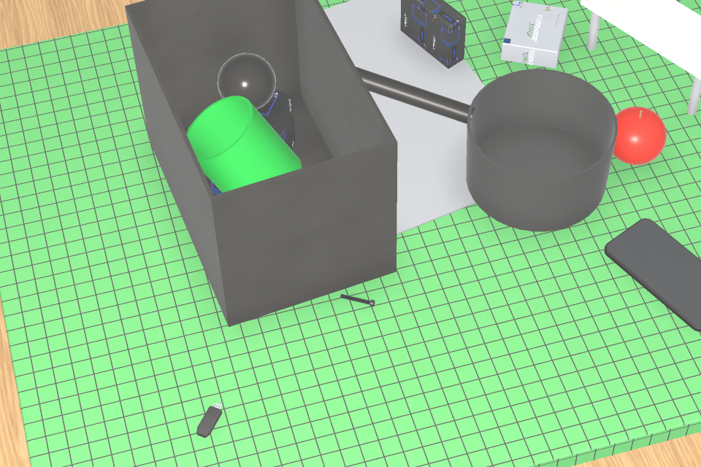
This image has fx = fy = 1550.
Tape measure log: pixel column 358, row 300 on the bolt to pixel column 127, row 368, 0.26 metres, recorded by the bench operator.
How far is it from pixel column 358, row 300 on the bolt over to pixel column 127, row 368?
0.26 metres
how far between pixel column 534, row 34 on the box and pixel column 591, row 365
about 0.47 metres
